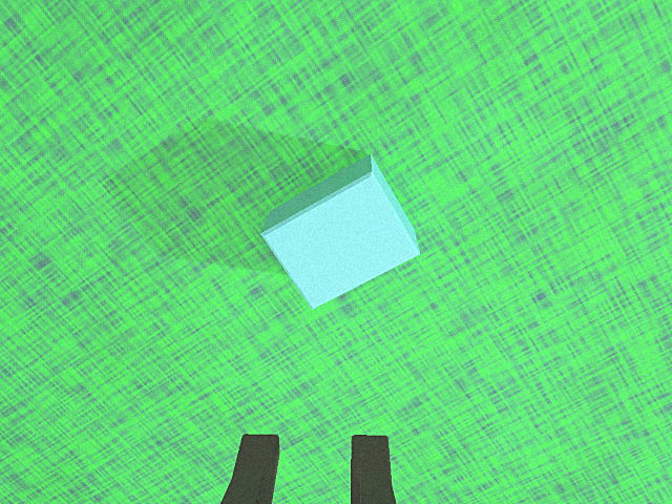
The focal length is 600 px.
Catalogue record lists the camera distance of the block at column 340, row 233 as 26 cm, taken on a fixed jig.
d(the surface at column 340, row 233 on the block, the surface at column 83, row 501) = 25.4 cm
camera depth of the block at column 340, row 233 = 26 cm
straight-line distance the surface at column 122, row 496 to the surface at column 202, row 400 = 9.2 cm
